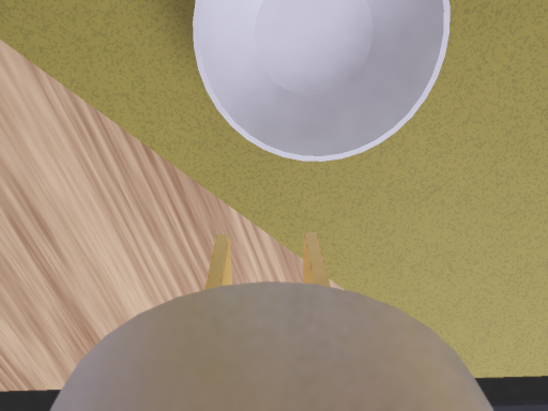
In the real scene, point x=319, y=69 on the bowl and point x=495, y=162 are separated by 13.3 cm, point to point.
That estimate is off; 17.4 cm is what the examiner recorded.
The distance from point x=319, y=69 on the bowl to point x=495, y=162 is 17.4 cm.
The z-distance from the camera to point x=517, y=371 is 47.3 cm.
